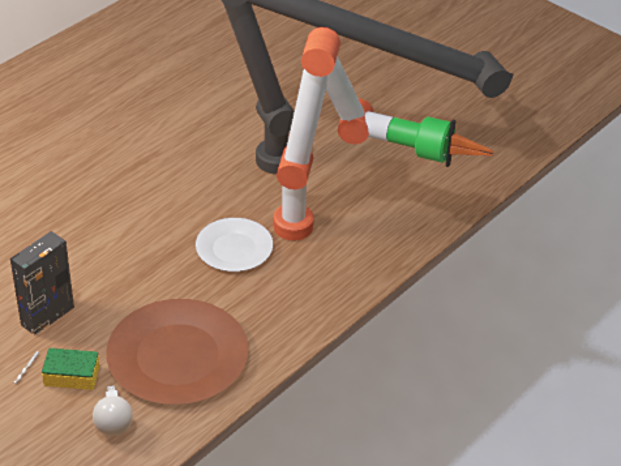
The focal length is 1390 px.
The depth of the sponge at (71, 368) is 8 ft.
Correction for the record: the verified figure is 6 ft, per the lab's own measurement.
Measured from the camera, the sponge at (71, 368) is 6 ft away.
